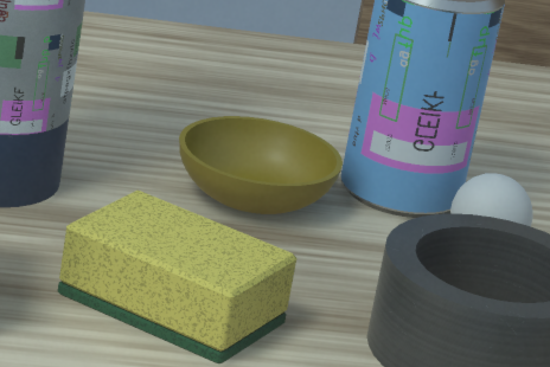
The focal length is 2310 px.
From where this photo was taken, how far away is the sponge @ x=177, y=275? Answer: Close to 1.032 meters.
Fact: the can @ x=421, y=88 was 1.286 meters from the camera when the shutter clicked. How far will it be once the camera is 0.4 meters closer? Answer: It works out to 0.886 meters.
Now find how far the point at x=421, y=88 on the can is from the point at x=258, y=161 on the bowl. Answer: Straight line: 0.112 meters.
